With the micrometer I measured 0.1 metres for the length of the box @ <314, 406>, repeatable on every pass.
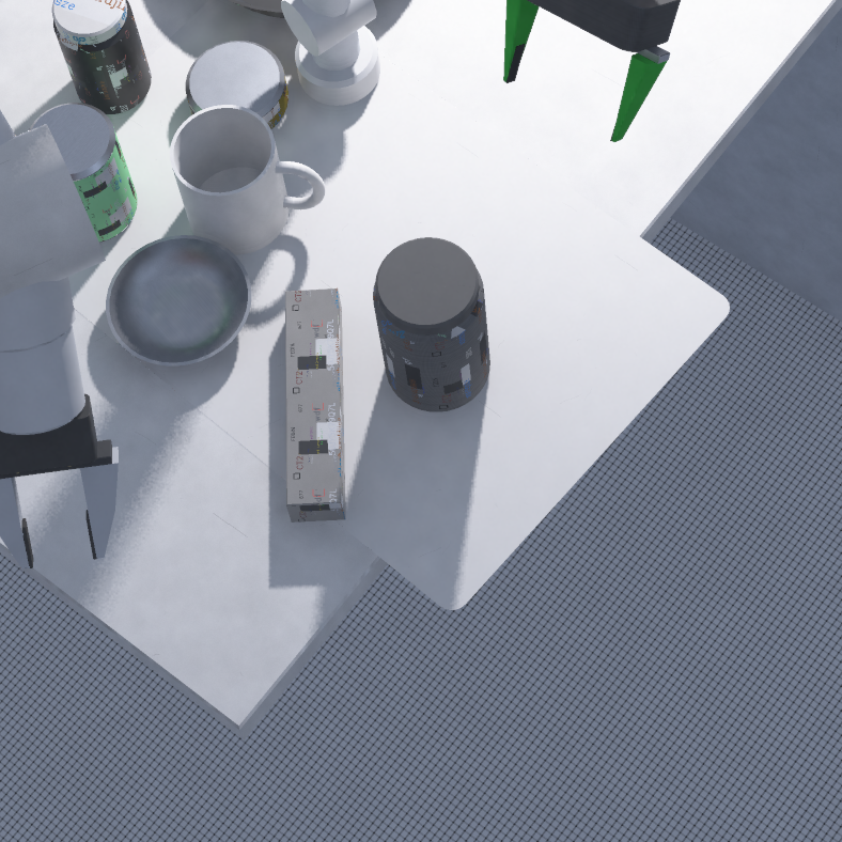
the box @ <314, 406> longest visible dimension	0.1 metres
